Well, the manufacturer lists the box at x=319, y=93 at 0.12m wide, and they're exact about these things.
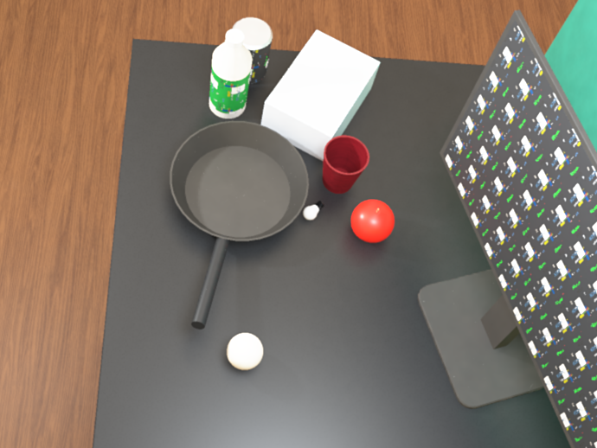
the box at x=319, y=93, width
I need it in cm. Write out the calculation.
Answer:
Actual size = 12.0 cm (your figure)
There's nothing to calculate: the width is 12.0 cm.
